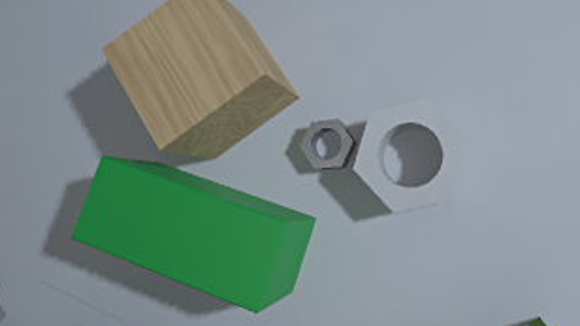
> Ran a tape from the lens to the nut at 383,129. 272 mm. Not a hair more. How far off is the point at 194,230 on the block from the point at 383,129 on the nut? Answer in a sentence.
It comes to 104 mm.
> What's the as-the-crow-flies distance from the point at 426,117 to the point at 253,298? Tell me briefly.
Straight line: 119 mm.
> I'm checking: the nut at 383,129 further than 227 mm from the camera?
yes
